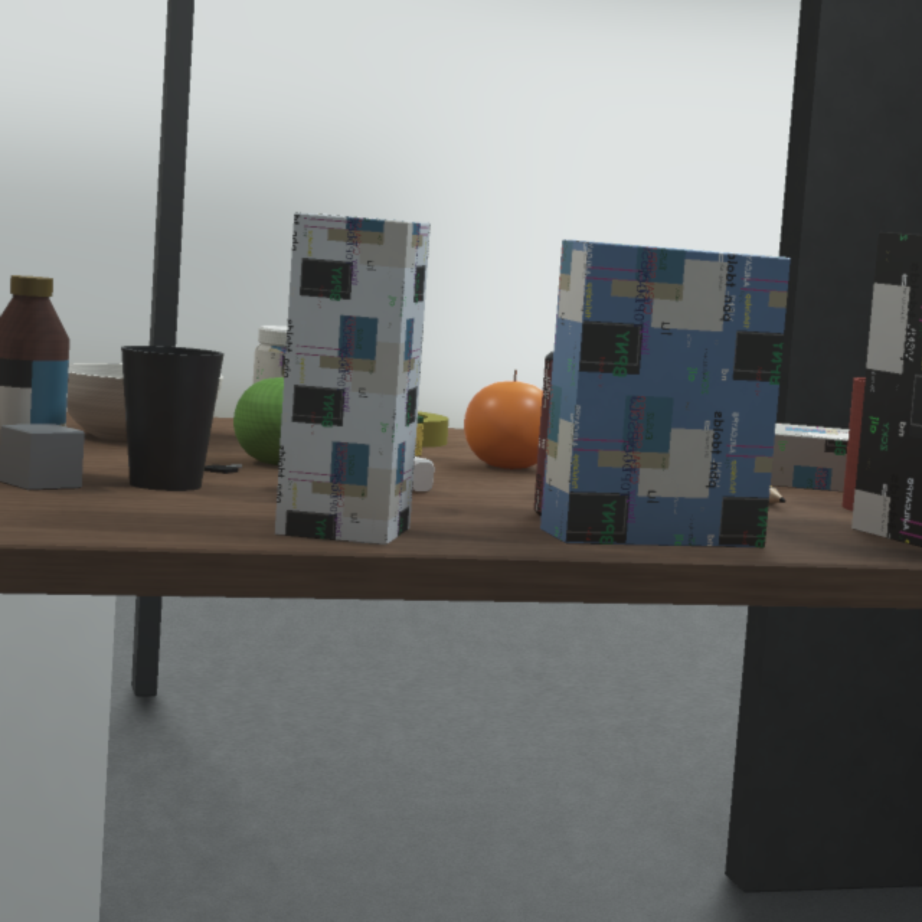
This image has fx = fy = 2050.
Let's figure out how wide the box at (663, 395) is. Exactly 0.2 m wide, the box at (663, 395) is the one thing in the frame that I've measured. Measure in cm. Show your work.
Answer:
Actual span = 20.0 cm, as given
There's nothing to calculate: the width is 20.0 cm.
